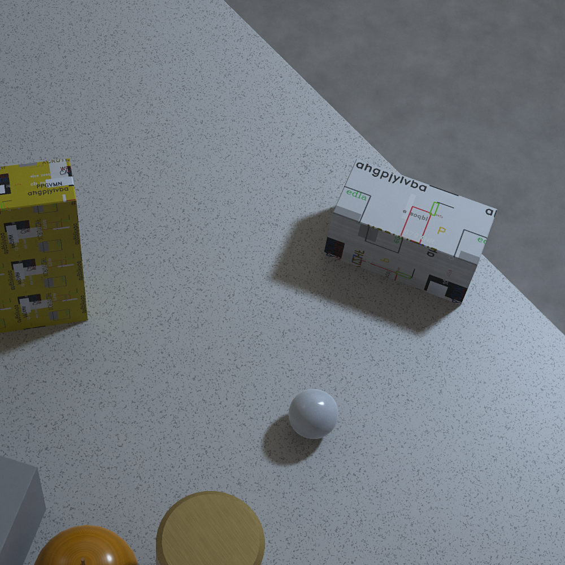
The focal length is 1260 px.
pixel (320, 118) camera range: 1184 mm
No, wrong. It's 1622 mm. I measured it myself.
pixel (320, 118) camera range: 1622 mm
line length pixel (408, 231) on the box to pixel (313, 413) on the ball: 243 mm
